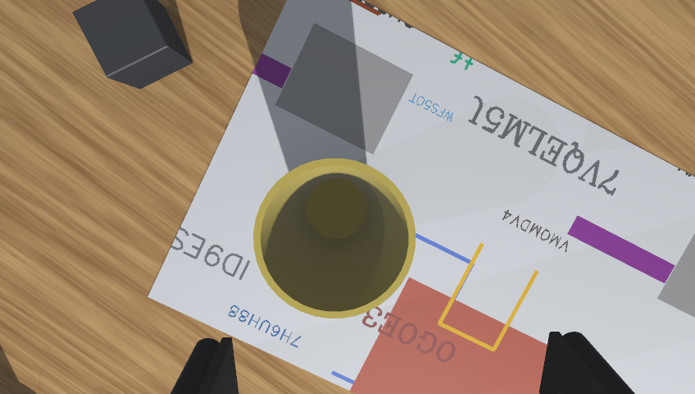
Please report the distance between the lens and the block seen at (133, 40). I'd estimate 22.2 centimetres.
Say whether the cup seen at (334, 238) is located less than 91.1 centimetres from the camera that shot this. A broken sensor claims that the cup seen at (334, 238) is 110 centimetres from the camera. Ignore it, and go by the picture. yes
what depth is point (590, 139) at Estimated at 27.1 centimetres.
